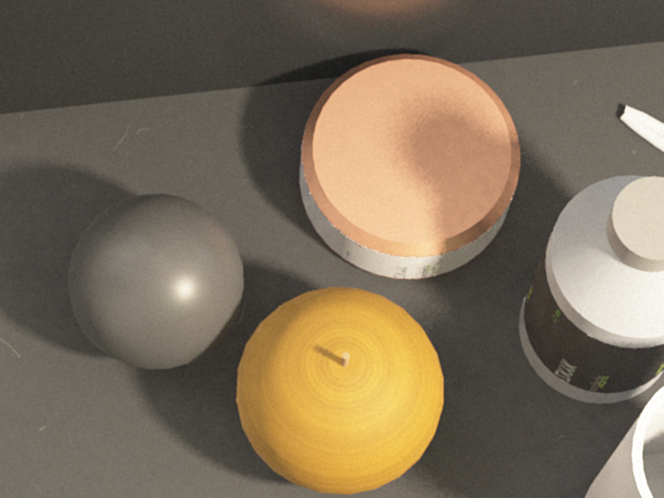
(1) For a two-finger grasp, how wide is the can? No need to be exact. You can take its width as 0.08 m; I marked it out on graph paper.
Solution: 0.08 m
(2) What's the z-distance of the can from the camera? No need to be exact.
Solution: 0.79 m
